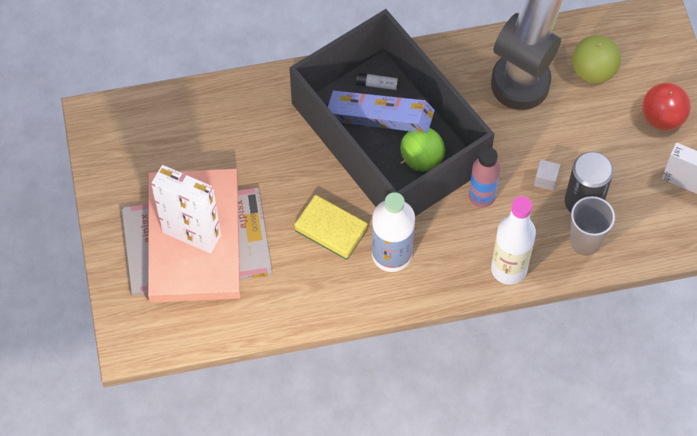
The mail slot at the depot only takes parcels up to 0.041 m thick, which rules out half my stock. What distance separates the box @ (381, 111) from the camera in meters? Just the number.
2.74
